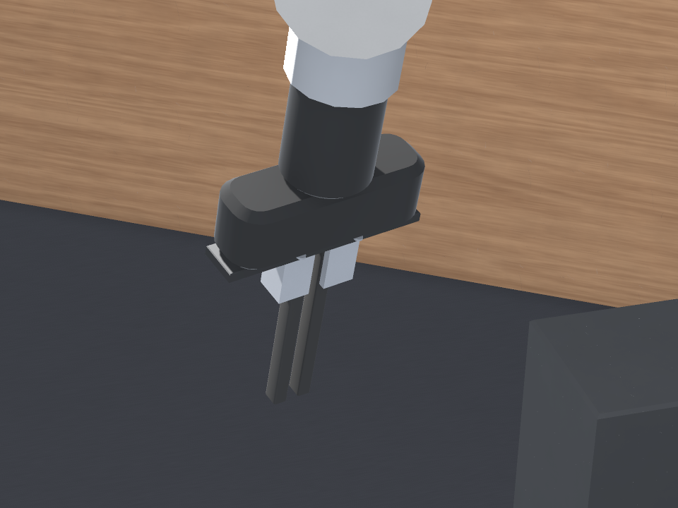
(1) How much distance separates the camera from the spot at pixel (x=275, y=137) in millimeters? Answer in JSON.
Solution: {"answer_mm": 3780}
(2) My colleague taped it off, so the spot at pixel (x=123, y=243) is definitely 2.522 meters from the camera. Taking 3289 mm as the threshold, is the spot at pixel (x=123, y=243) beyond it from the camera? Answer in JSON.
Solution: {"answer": false}
